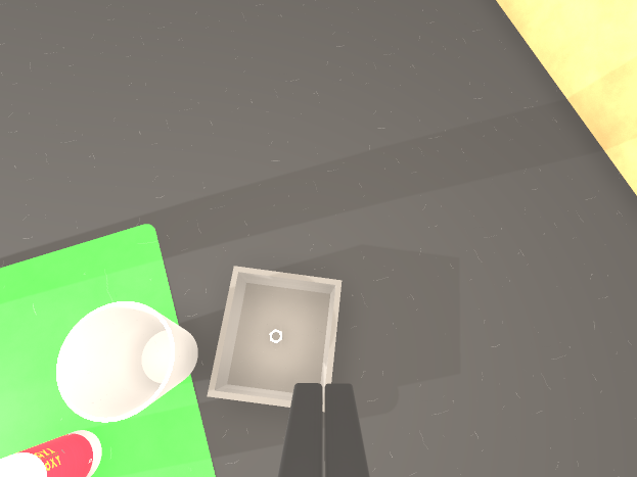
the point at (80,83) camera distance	45.7cm
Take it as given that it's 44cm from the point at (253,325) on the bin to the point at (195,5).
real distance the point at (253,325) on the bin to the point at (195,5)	44cm
